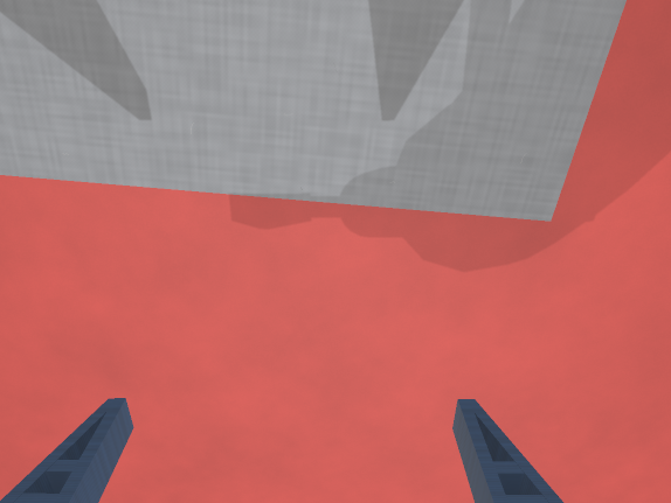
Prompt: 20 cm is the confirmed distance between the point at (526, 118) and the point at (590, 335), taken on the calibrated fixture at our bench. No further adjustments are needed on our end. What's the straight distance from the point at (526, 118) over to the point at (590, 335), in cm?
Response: From the point at (526, 118) to the point at (590, 335) it is 20 cm.

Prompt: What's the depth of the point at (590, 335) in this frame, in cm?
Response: In camera coordinates, the point at (590, 335) has a depth of 39 cm.

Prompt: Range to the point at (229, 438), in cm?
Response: The point at (229, 438) is at a depth of 44 cm.

